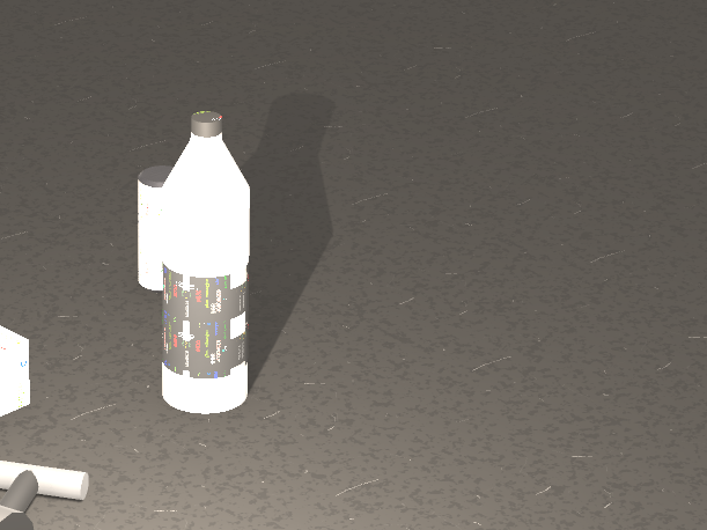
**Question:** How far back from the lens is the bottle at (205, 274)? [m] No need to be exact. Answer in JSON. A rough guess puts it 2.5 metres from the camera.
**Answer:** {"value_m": 3.1}

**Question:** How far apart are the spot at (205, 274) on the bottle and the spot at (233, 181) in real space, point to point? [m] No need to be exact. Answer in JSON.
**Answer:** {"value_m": 0.1}

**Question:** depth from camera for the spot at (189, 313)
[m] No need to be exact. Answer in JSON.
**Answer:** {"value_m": 3.1}

